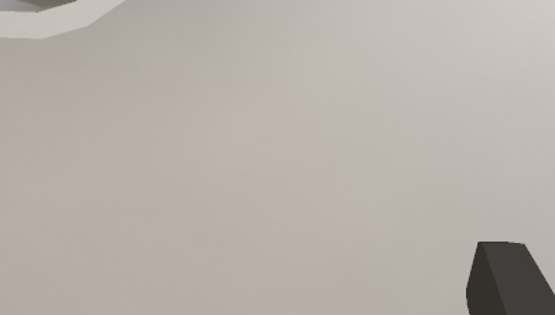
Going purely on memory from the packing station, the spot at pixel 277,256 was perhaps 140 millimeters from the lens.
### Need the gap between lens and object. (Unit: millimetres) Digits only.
182

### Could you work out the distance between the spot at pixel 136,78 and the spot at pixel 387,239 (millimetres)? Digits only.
65

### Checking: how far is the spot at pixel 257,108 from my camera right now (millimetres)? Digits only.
171

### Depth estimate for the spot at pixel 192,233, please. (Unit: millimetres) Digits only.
179

